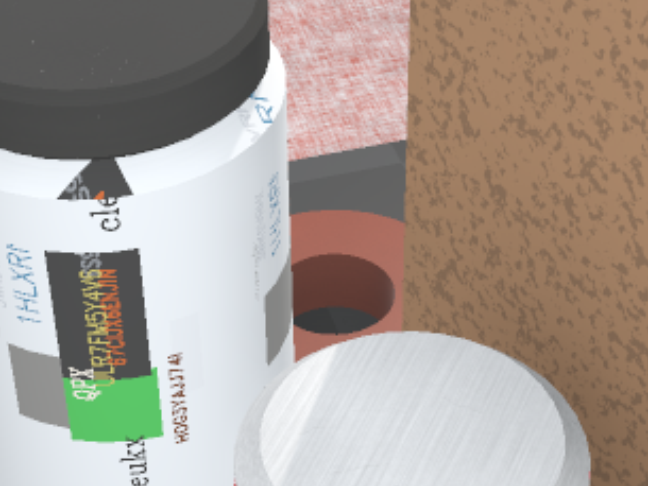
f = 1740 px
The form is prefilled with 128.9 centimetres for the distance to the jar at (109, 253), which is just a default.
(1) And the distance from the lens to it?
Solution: around 31.3 centimetres
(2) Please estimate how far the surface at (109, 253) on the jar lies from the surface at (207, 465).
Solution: around 6.2 centimetres
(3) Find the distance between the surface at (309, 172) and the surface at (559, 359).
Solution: around 25.2 centimetres
